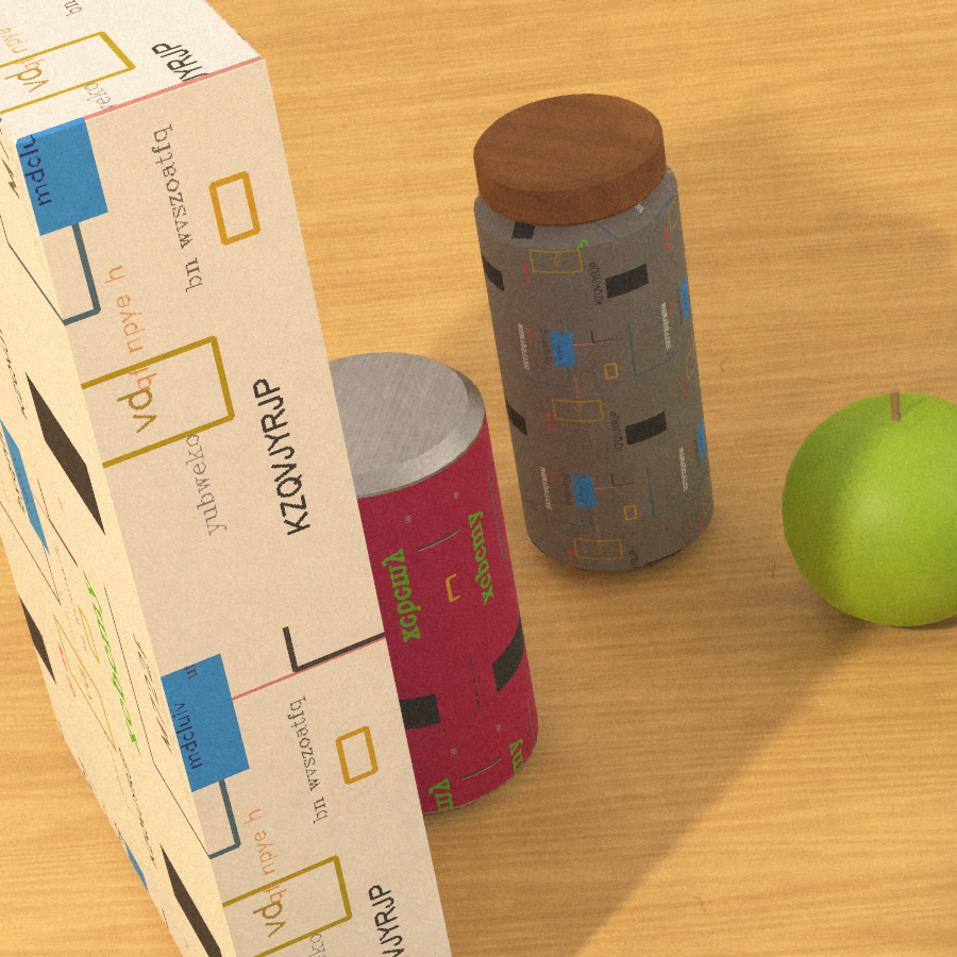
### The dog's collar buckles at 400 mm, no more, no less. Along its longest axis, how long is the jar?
about 150 mm

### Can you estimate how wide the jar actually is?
about 60 mm

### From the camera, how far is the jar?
about 804 mm

